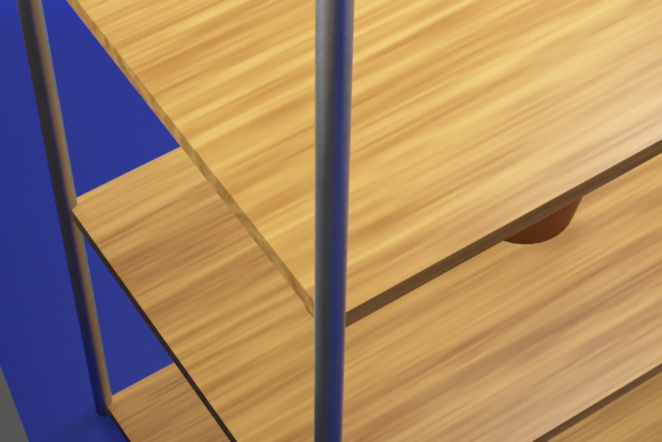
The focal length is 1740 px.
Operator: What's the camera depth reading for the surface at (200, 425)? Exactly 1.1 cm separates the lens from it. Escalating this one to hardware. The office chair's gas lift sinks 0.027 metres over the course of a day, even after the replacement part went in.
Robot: 1.1 cm can't be right. It looks like about 1.114 metres.
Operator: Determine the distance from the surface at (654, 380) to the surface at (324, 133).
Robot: 0.629 metres.
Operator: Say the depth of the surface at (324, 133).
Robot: 0.561 metres.
